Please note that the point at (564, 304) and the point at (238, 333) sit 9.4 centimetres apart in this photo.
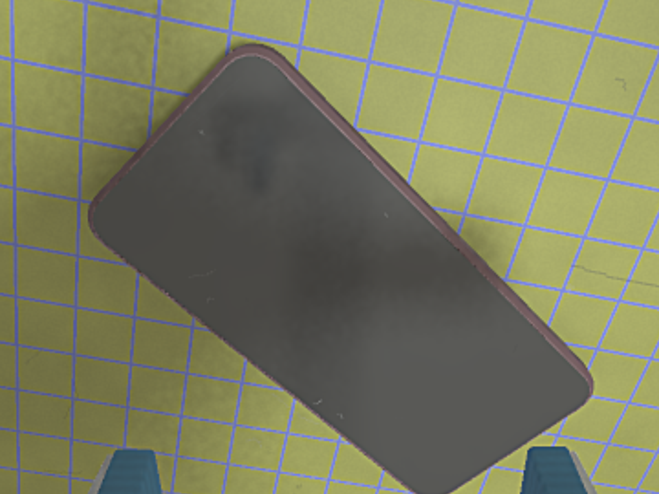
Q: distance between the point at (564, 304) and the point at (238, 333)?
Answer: 9.4 centimetres
